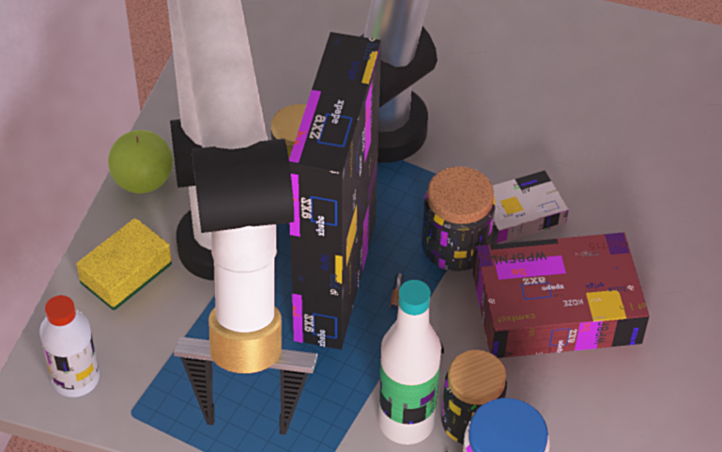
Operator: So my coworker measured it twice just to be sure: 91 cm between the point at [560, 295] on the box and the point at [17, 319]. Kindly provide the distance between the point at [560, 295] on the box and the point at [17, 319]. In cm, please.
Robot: 91
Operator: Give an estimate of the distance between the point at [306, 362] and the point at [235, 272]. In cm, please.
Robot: 12
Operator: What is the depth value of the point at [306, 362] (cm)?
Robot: 145
